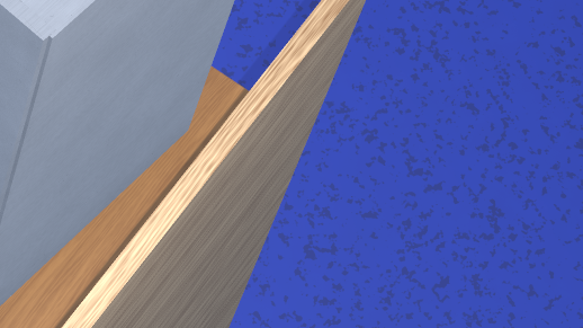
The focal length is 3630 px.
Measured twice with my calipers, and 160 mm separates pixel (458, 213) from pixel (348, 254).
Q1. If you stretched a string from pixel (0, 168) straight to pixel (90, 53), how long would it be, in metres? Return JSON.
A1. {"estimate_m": 0.15}

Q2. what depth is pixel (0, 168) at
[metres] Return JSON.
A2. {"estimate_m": 3.24}

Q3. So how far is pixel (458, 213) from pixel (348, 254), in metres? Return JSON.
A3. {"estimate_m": 0.16}

